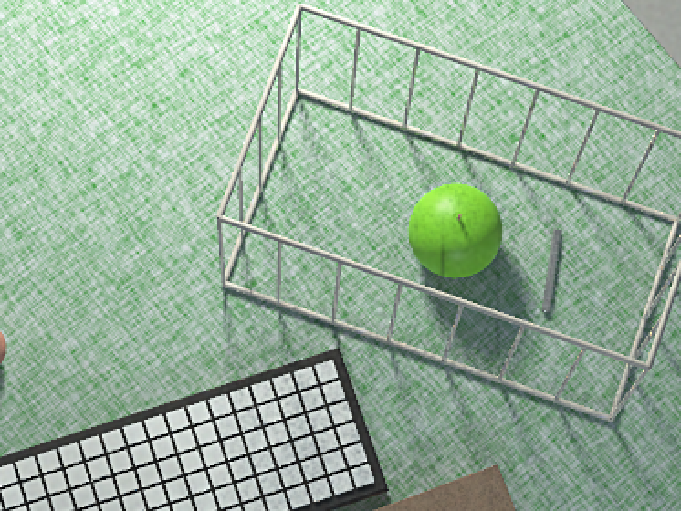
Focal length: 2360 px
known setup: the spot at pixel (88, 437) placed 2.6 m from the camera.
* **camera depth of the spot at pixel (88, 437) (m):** 2.6
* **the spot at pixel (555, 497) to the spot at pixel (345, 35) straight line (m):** 0.6
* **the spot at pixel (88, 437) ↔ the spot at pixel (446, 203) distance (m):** 0.5
